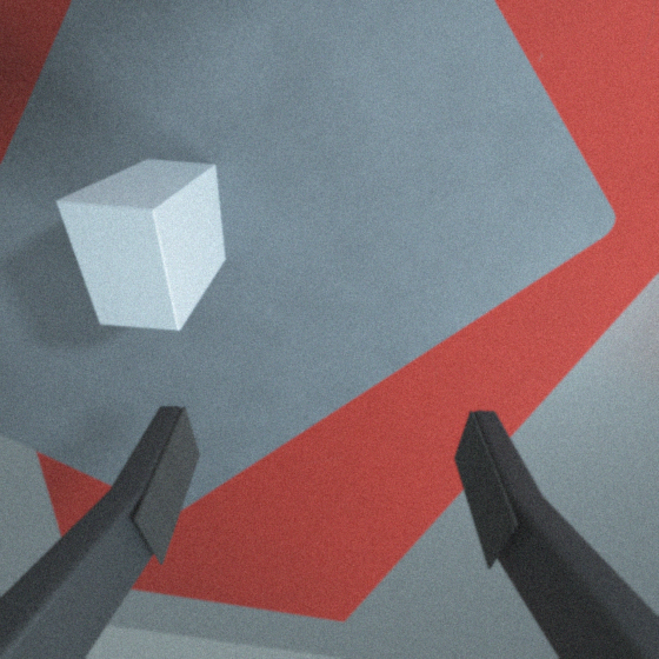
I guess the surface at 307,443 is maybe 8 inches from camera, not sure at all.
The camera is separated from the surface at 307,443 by 16 inches.
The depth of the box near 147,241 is 7 inches.
